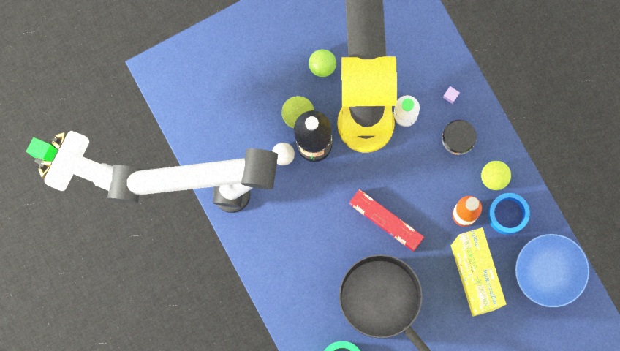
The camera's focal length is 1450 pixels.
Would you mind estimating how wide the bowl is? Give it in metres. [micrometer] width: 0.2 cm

It looks closer to 0.2 m, so I'd double-check that 0.2 cm.

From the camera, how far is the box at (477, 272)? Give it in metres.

3.3 m

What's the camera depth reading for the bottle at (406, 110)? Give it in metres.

3.5 m

